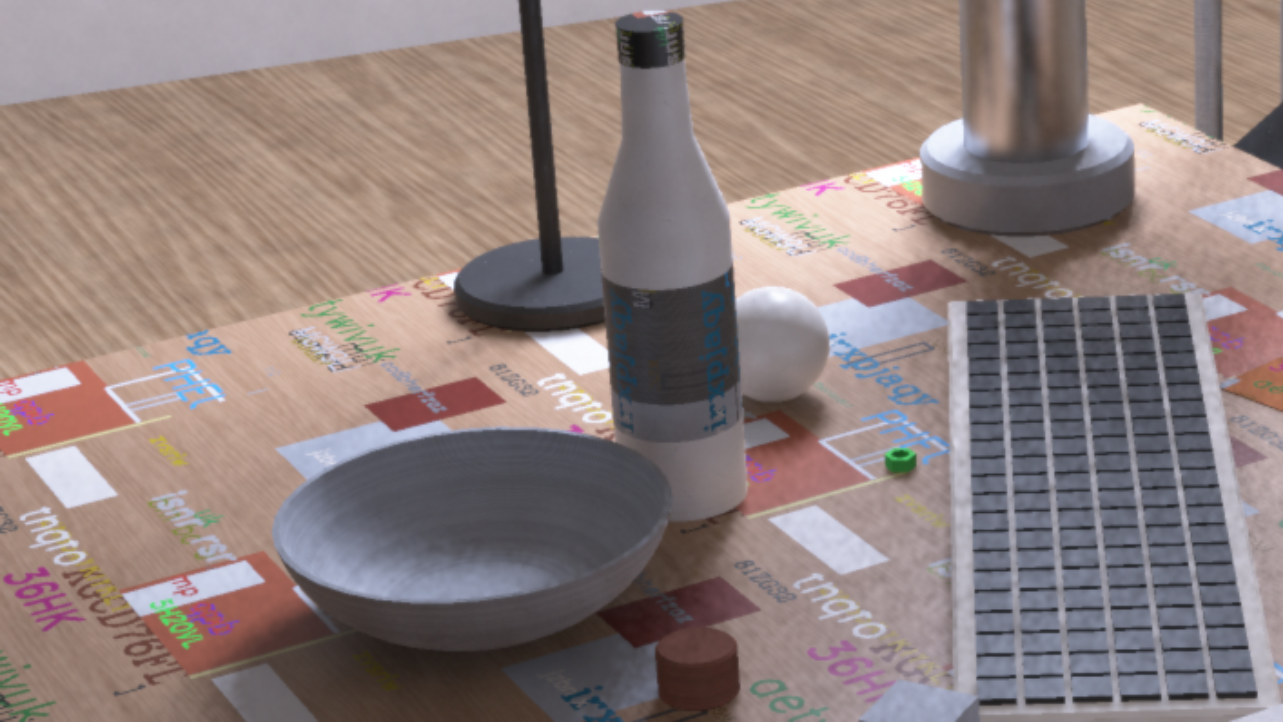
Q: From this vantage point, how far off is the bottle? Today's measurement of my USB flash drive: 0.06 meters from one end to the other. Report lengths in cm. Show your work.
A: Real size ≈ 23.6 cm
Edge pixels: (647, 11), (686, 519)
Size in pixels = √((686 − 647)² + (519 − 11)²) = 509 px
Focal length ≈ 3420 px
Distance from the camera = focal length × real size / size in pixels = 3420 × 23.6 / 509 = 158.6 cm
